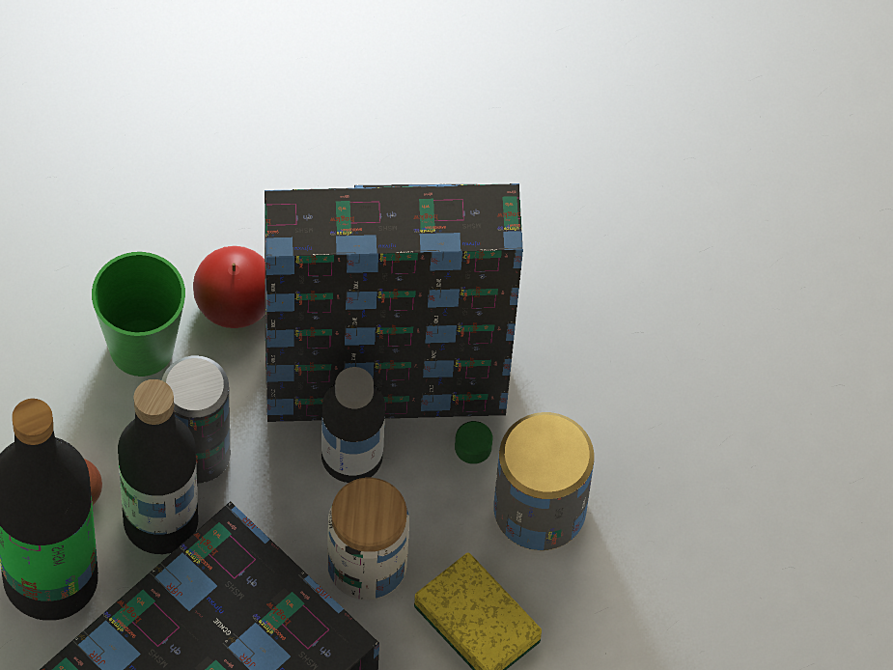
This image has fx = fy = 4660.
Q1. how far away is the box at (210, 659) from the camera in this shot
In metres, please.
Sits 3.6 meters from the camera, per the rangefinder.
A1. 3.6 meters

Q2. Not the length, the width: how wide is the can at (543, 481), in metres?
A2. 0.07 meters

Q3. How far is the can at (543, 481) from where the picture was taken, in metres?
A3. 3.61 meters

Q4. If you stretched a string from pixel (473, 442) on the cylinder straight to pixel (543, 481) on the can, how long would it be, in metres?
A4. 0.13 meters

